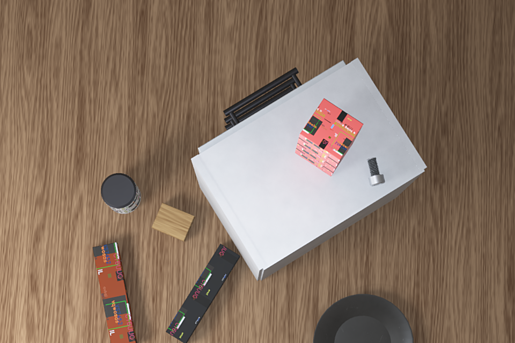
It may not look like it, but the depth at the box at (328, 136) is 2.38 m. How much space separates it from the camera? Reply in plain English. That's given as 2.38 m.
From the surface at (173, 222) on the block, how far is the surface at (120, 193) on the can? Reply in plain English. Straight line: 0.16 m.
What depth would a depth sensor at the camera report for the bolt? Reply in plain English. That's 2.6 m.
